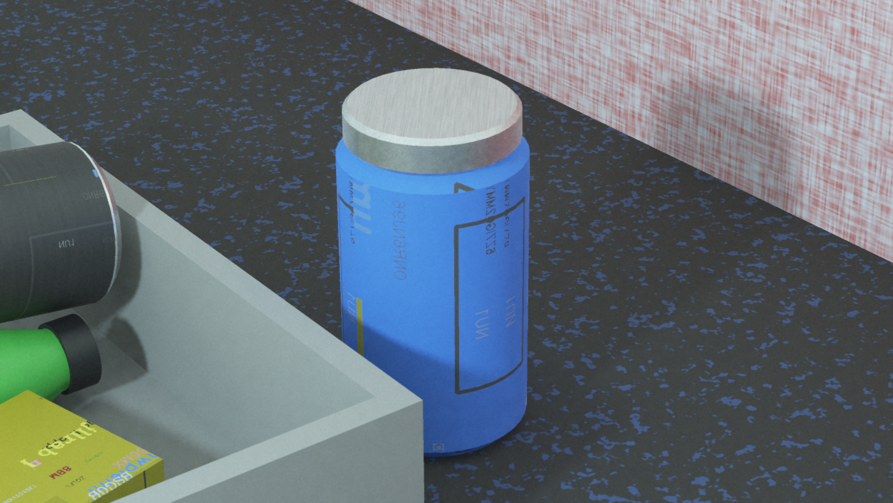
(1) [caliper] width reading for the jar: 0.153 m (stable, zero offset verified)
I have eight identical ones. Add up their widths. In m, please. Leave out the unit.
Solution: 1.224
